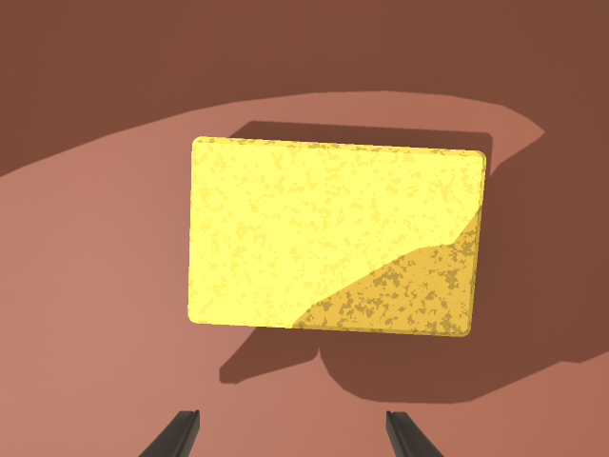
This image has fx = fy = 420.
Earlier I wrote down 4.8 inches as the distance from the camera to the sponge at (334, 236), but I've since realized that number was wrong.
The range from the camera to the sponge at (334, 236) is 5.1 inches.
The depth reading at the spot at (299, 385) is 6.6 inches.
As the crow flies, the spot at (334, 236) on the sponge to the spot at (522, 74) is 3.7 inches.
